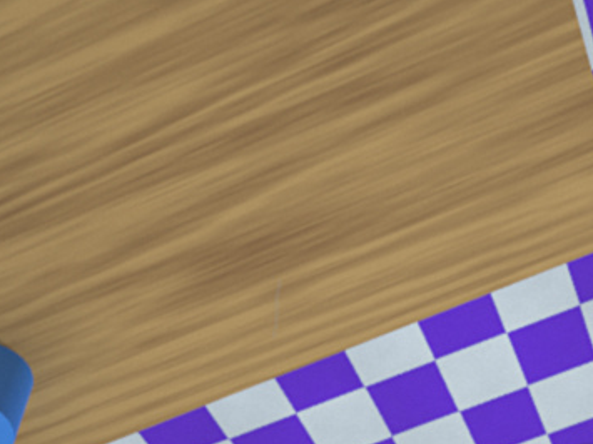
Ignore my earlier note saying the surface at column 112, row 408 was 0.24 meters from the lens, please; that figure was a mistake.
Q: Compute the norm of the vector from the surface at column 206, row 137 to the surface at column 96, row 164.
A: 0.03 meters.
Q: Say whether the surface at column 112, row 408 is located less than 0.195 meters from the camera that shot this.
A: No.
